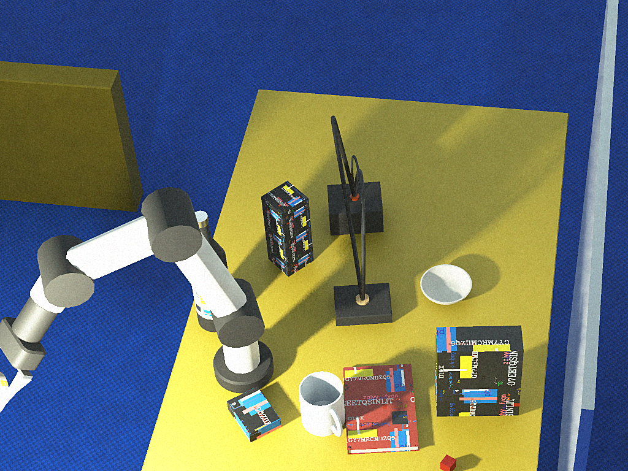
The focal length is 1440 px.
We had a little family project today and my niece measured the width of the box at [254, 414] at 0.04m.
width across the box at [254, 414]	0.04m
